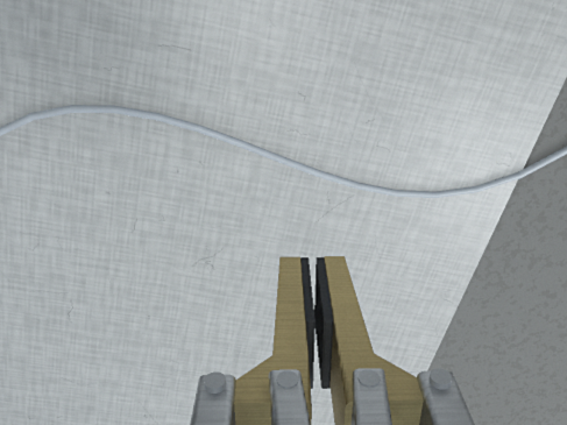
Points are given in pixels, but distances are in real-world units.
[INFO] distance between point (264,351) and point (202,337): 4cm
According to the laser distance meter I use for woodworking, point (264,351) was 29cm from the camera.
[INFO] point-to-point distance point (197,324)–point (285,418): 19cm
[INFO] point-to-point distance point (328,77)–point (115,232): 12cm
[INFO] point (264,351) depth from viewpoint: 29cm
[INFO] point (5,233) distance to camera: 25cm
